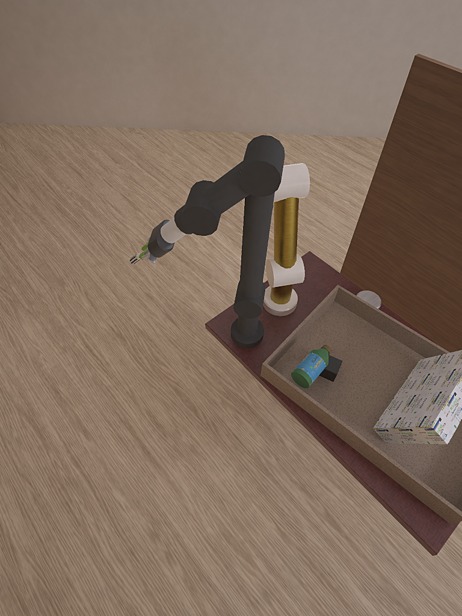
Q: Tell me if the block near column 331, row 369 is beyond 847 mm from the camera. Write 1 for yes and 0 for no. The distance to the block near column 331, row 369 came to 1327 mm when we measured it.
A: 1
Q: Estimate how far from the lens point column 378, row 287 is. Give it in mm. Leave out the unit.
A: 2081
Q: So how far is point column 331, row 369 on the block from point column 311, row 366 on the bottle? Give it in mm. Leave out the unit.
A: 107
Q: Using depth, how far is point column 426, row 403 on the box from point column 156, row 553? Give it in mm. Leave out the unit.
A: 1355
